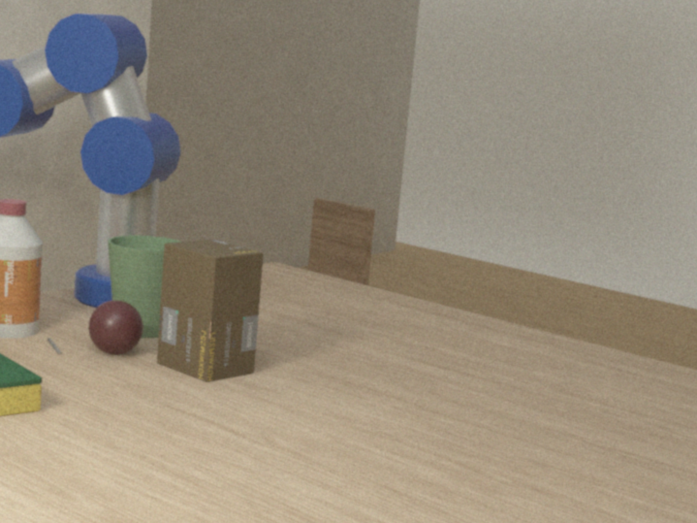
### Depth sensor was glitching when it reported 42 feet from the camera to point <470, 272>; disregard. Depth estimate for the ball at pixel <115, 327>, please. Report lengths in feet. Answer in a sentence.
The camera sees the ball at pixel <115, 327> at a depth of 4.4 feet.

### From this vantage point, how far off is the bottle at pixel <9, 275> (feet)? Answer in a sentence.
The depth at the bottle at pixel <9, 275> is 4.5 feet.

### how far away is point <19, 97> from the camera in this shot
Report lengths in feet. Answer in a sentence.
The camera sees point <19, 97> at a depth of 5 feet.

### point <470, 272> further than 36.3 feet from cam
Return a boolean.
false

